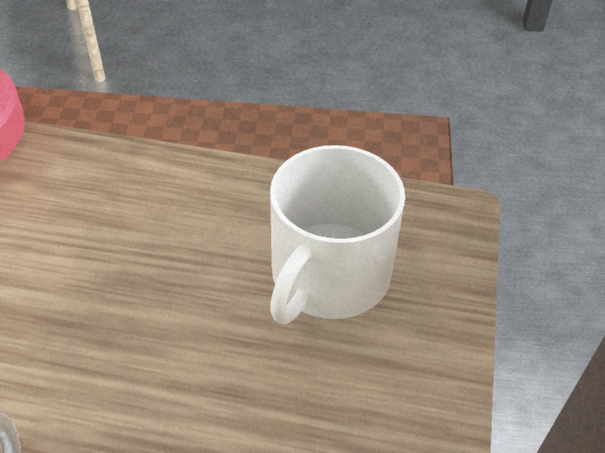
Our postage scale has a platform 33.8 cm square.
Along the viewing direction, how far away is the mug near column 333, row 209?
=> about 55 cm
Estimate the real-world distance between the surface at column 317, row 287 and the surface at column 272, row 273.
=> about 5.3 cm
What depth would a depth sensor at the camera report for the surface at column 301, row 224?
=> about 55.2 cm
